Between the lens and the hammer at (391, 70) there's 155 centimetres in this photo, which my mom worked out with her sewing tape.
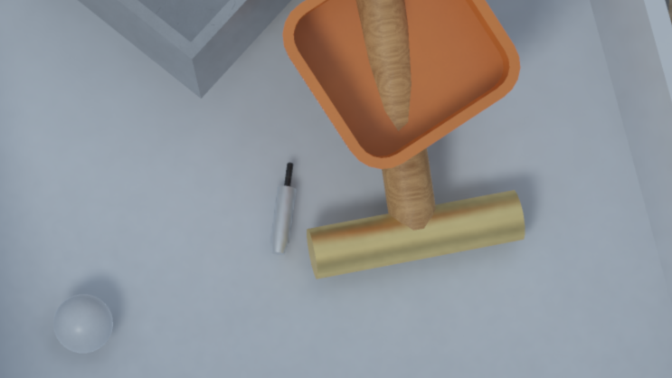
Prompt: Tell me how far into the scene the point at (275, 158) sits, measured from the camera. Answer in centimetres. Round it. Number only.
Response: 162

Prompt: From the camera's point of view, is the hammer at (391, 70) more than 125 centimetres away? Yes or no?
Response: Yes

